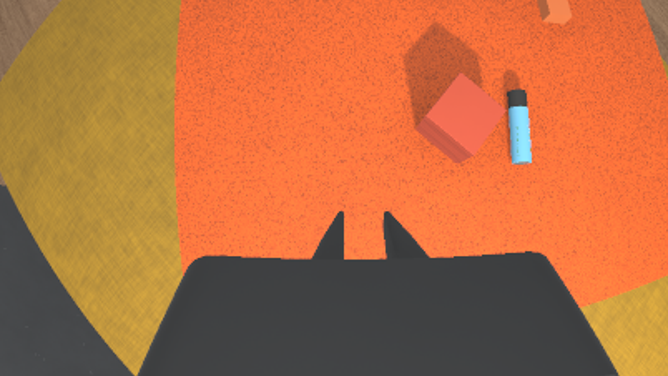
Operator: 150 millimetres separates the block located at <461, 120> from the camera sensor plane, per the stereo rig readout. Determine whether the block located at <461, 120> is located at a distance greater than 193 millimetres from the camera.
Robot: no
